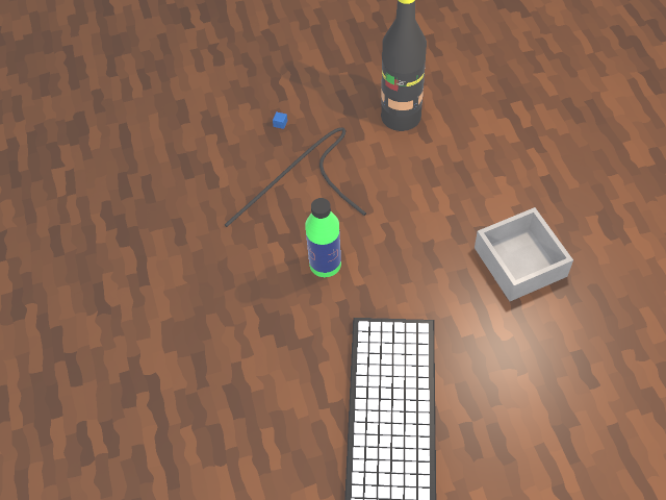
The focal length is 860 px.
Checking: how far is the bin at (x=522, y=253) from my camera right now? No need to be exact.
1.5 m

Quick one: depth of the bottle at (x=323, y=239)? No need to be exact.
1.4 m

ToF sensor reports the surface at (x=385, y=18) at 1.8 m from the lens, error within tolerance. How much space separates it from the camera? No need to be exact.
1.8 m

